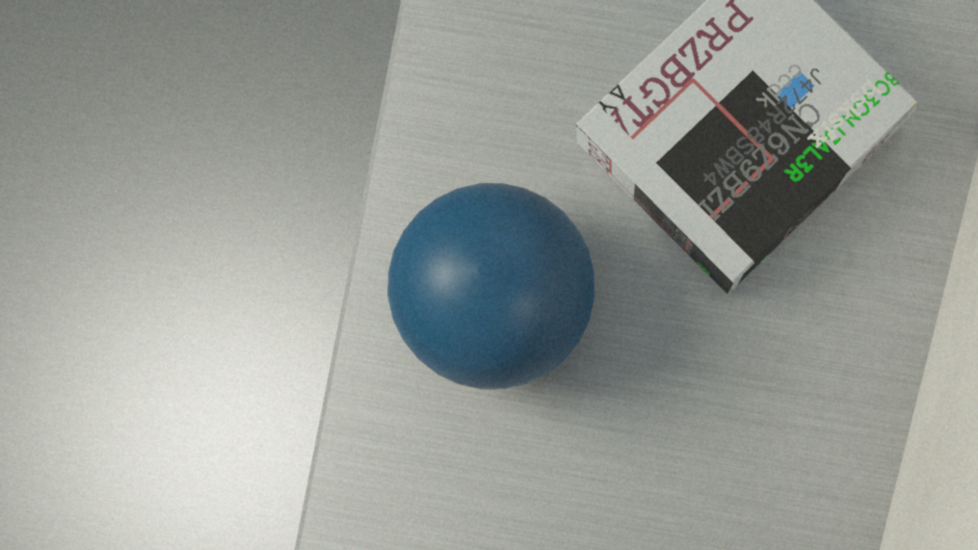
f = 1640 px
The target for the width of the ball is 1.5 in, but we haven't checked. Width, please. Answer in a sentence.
The ball has a width of 2.5 in.

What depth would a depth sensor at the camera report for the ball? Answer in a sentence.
The camera sees the ball at a depth of 19.5 in.

